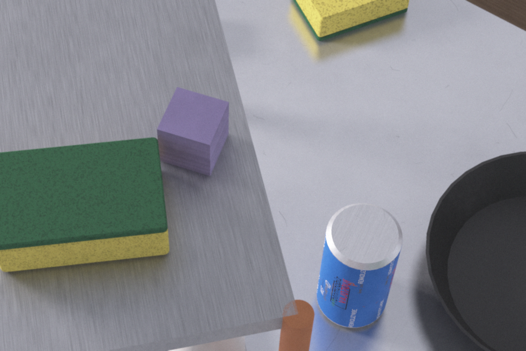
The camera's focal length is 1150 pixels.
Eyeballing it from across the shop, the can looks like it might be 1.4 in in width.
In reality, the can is 2.5 in wide.
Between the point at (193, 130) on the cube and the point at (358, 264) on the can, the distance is 11.2 in.
